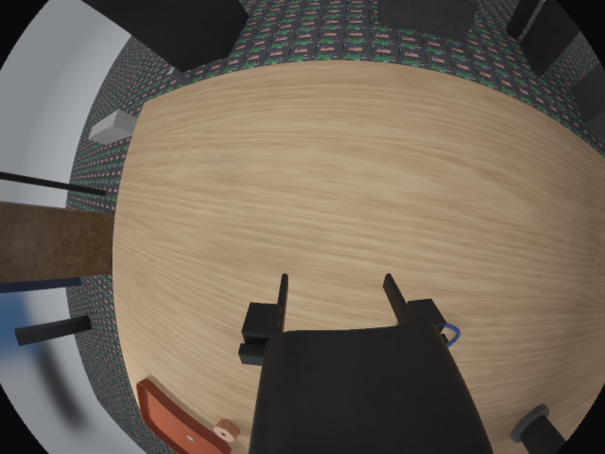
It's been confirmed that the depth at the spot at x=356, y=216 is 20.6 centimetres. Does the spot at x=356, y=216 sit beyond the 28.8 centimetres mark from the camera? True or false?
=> False
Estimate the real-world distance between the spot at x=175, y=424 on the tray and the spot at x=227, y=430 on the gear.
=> 22.8 centimetres
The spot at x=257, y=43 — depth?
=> 103.8 centimetres
